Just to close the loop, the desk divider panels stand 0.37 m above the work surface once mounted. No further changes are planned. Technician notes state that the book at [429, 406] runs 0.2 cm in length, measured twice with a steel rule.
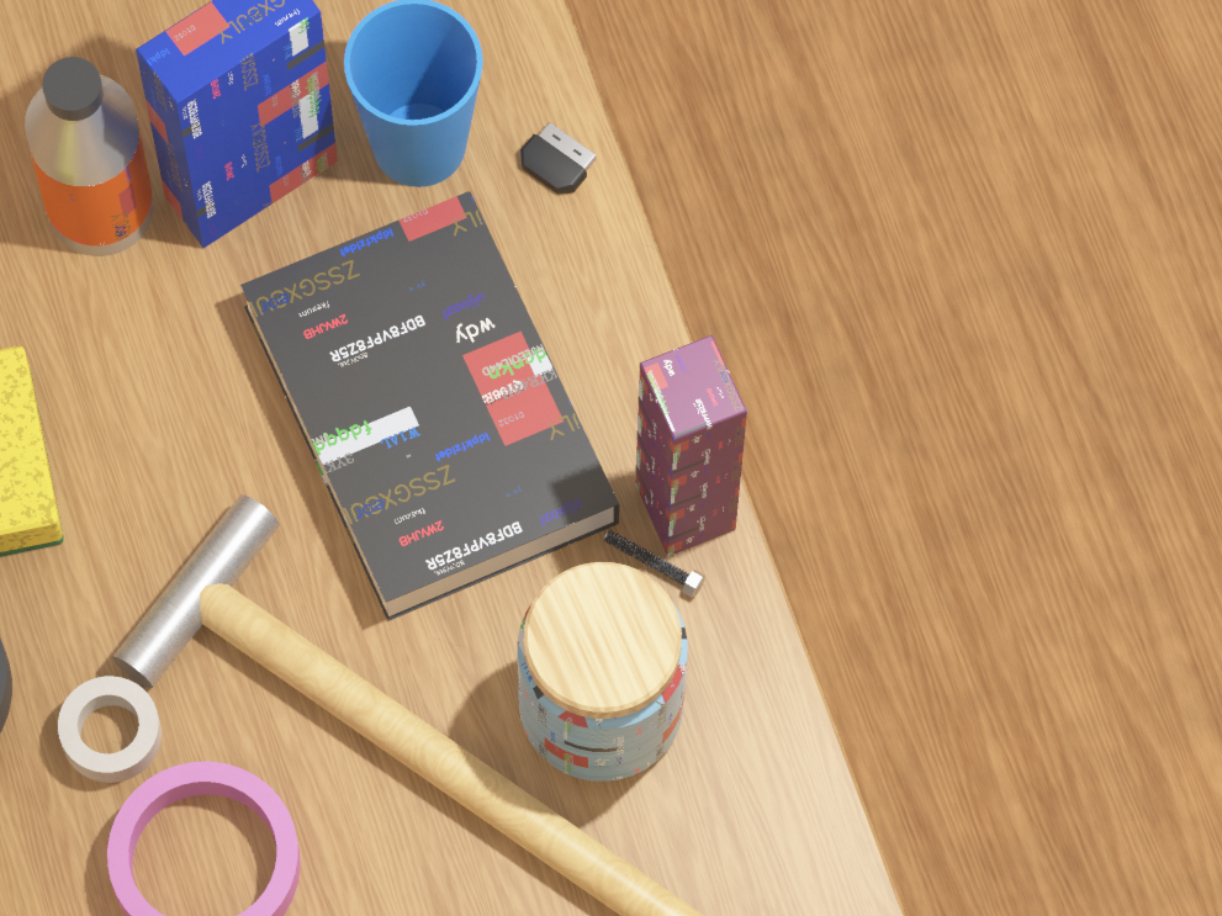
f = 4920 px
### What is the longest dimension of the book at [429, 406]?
About 0.2 m, going by the photo. Is 0.2 cm a typo?

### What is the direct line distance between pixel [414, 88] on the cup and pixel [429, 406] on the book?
roughly 0.19 m

